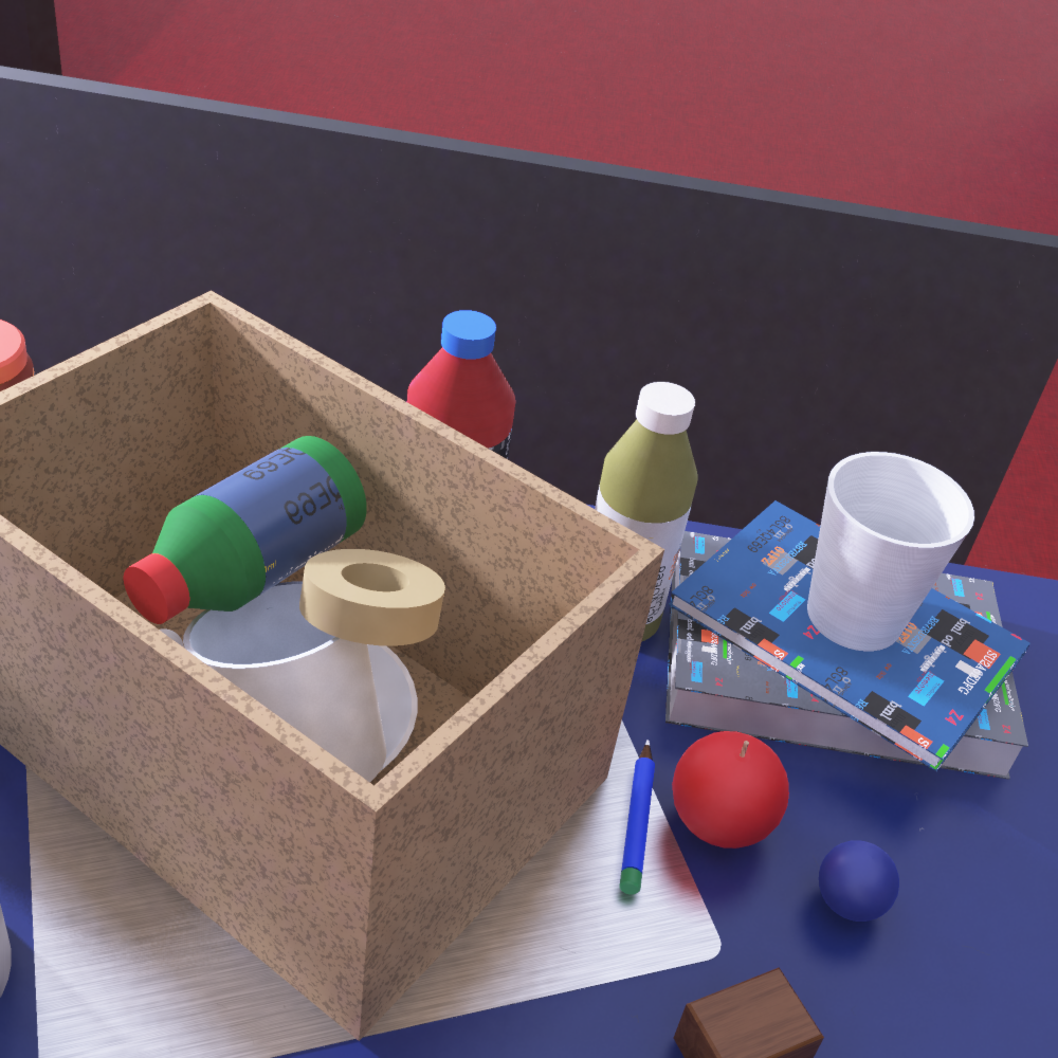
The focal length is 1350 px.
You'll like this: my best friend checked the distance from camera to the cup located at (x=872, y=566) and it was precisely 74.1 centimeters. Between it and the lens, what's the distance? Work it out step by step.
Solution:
Depth ≈ 74.1 cm (given)
No estimate is needed, so the answer is 74.1 cm.
